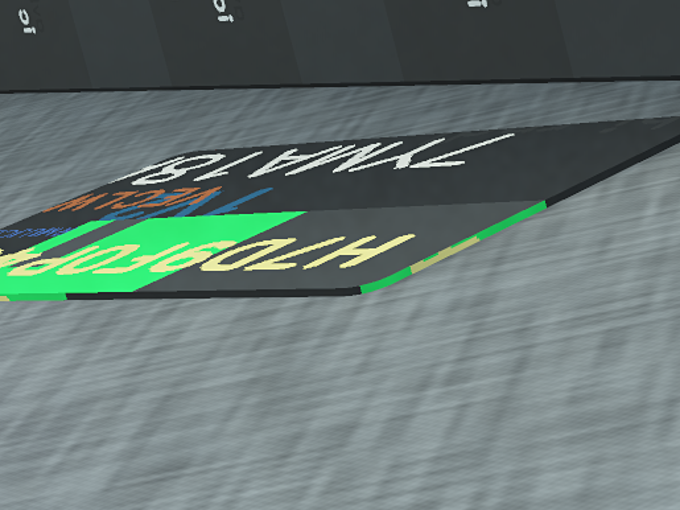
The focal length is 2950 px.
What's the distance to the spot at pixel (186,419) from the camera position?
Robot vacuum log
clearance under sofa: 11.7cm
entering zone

24.3cm

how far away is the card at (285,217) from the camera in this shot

31cm

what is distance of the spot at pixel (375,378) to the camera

24.1cm

